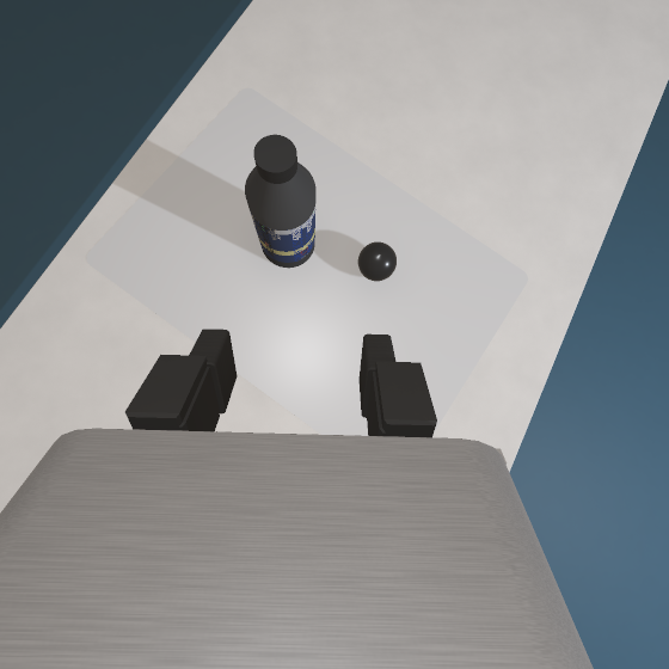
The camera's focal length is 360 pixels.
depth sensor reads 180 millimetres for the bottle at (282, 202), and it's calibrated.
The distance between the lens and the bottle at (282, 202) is 180 millimetres.
